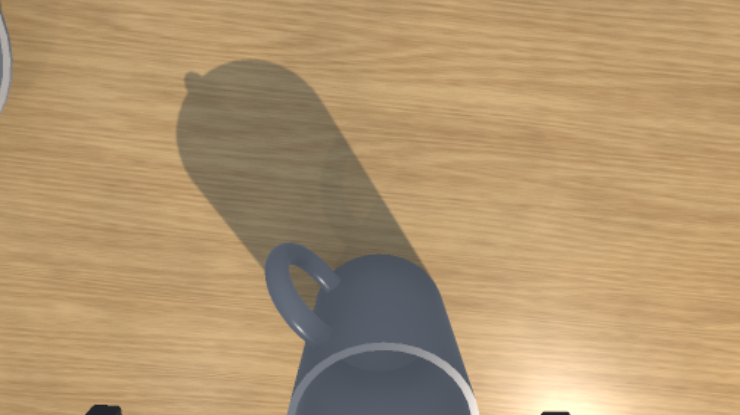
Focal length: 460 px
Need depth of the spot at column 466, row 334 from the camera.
260 millimetres

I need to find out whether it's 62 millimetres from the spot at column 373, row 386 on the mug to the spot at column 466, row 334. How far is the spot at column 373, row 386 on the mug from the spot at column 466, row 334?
59 millimetres

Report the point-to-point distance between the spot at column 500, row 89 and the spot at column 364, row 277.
113 millimetres

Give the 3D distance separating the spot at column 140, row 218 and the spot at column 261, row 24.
119 millimetres

